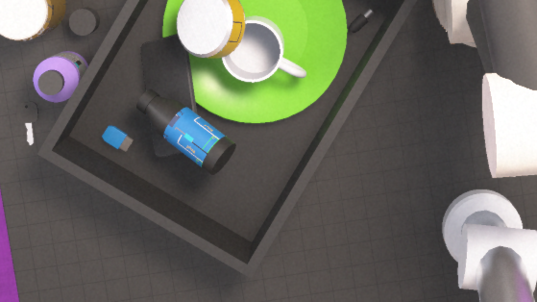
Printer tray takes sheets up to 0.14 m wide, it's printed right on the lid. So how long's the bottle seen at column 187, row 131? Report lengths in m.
0.13
